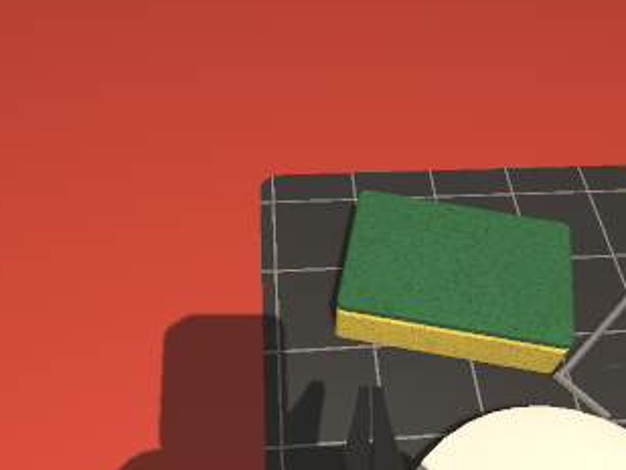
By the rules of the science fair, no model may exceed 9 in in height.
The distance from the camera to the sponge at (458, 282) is 11 in.
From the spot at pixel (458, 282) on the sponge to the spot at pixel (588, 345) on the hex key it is 3 in.
